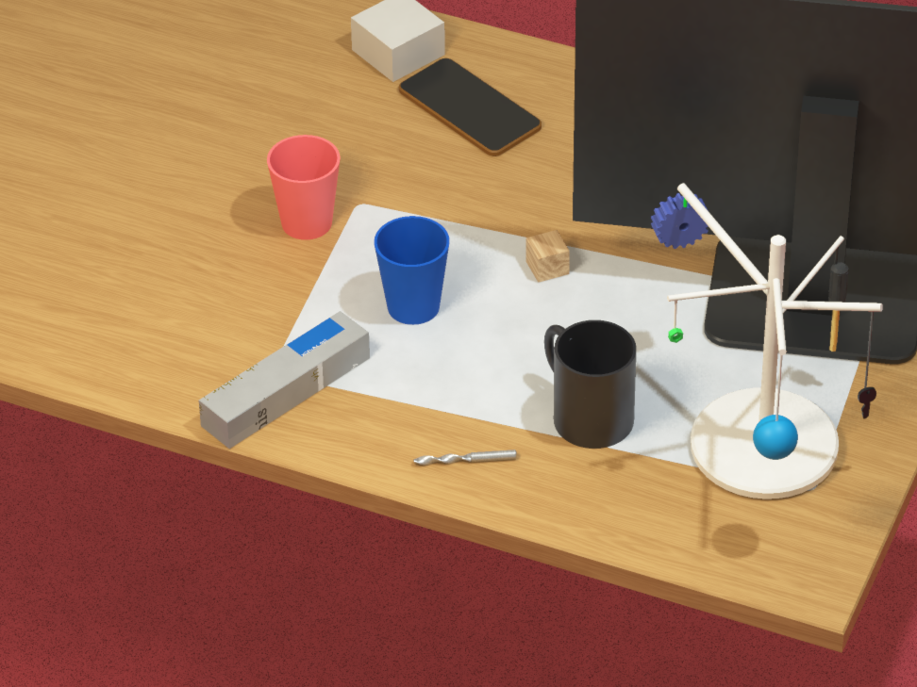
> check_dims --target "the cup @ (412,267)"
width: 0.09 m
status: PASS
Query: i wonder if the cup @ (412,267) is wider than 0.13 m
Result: No.
